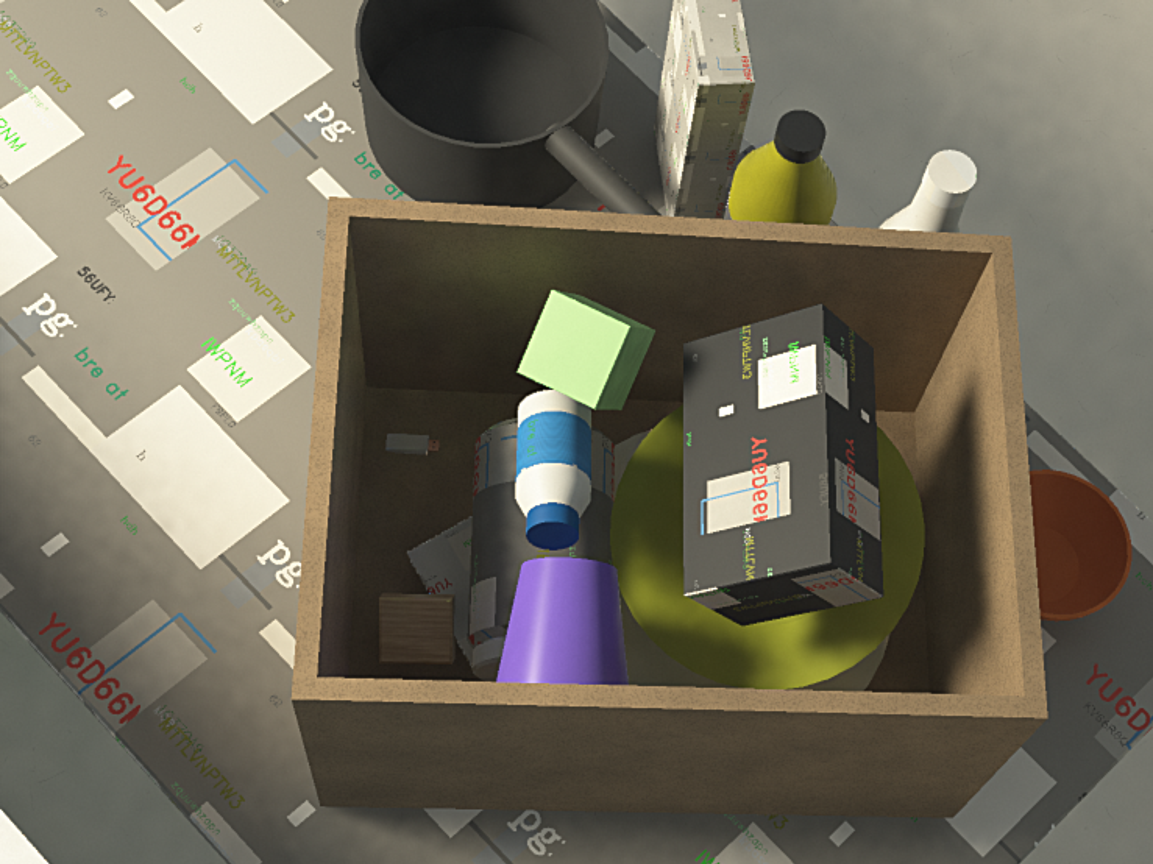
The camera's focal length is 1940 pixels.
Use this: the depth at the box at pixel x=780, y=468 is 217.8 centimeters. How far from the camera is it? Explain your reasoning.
Distance from the camera = 217.8 cm (as stated)
No estimate is needed, so the answer is 217.8 cm.
